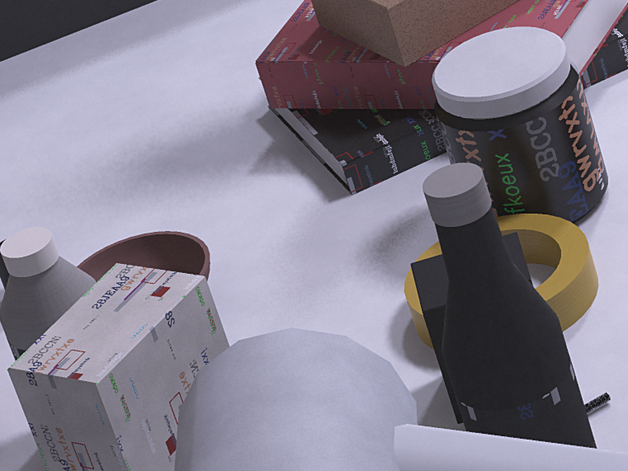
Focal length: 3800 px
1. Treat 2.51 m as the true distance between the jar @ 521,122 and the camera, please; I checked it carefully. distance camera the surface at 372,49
About 2.7 m
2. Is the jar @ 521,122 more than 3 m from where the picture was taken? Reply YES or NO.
NO
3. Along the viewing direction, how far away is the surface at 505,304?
About 2.14 m
